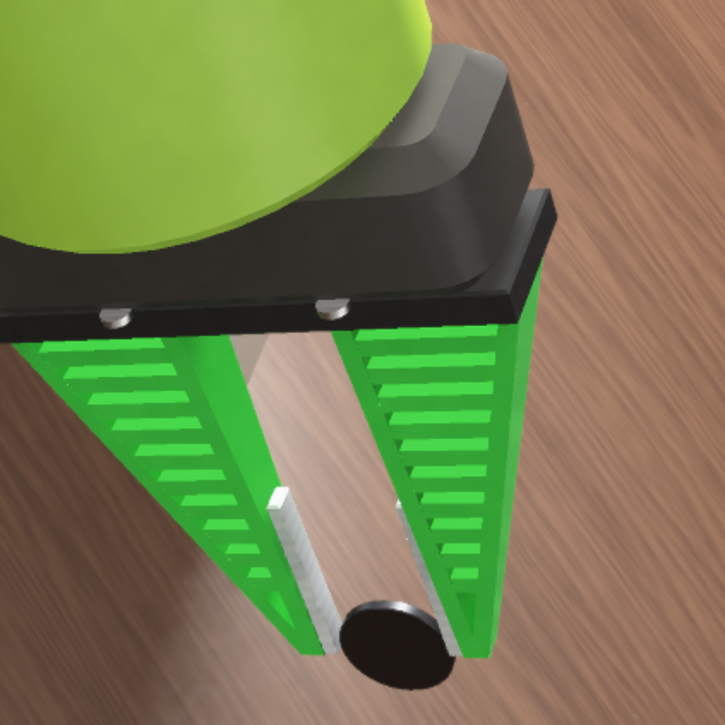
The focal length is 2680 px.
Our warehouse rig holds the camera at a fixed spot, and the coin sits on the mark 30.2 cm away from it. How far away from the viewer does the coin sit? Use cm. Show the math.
Depth ≈ 30.2 cm (from the question)
There's nothing to calculate: the depth is 30.2 cm.
